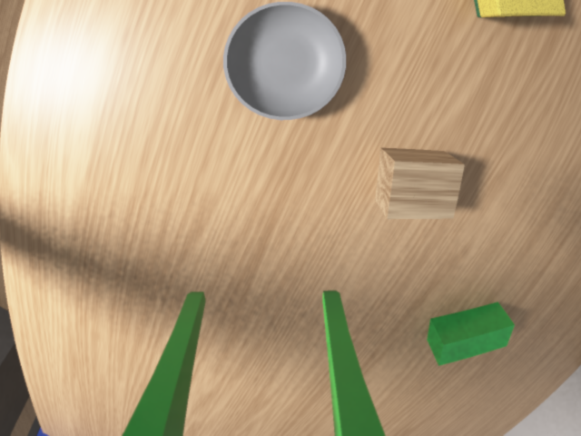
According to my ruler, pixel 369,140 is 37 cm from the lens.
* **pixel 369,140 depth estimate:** 37 cm
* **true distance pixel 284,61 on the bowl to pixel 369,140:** 13 cm
